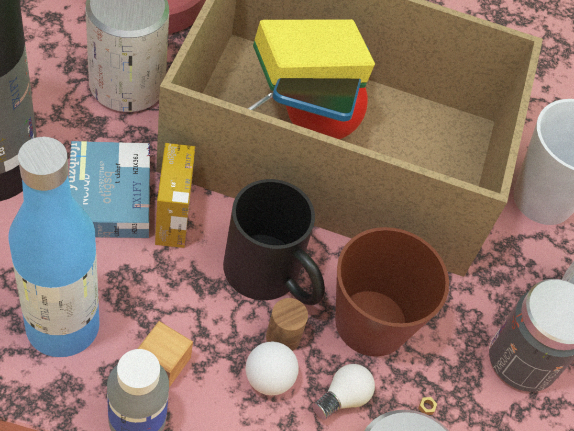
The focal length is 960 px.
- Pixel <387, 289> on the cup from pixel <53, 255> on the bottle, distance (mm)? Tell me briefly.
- 312 mm or so.
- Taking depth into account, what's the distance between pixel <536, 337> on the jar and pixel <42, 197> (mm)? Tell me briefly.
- My estimate is 394 mm.
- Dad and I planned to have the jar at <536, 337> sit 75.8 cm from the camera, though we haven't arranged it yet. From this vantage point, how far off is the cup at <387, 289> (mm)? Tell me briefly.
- I'd say 840 mm.
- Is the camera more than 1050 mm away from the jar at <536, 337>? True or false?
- false
